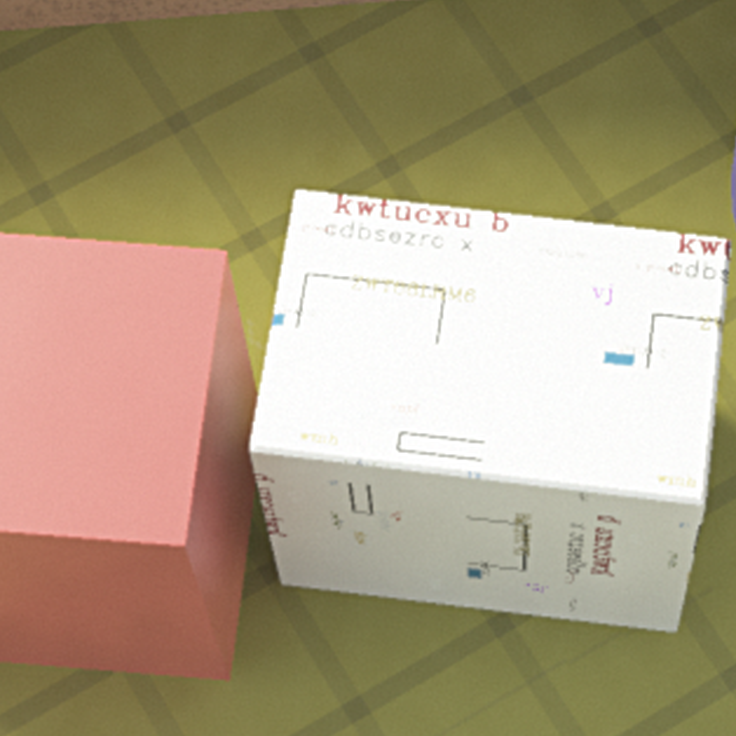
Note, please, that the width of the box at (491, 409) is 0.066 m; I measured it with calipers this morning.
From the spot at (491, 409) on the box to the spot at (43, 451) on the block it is 0.065 m.
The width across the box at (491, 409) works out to 0.066 m.
